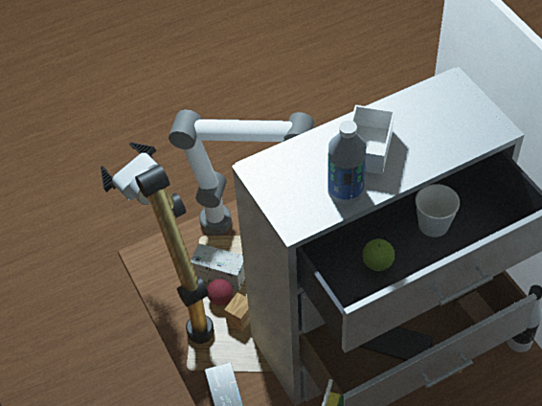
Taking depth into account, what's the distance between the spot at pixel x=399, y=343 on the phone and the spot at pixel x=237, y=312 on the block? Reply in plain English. Estimated: 0.42 meters.
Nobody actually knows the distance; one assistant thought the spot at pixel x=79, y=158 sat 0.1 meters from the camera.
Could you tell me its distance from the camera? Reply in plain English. 3.66 meters or so.
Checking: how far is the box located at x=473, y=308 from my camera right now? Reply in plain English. 2.09 meters, roughly.
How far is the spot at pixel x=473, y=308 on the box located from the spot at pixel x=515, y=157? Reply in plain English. approx 0.39 meters
